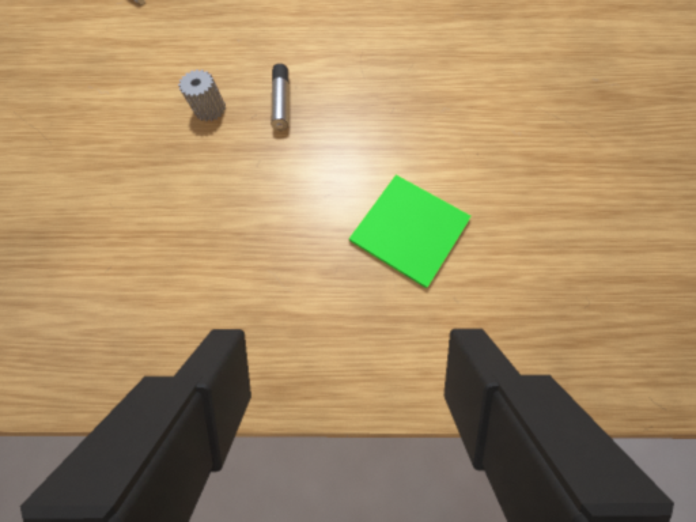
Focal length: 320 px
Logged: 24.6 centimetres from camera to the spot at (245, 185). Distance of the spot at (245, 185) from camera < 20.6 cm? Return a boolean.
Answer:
false
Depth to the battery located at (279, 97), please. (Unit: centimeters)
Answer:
25.6 cm.
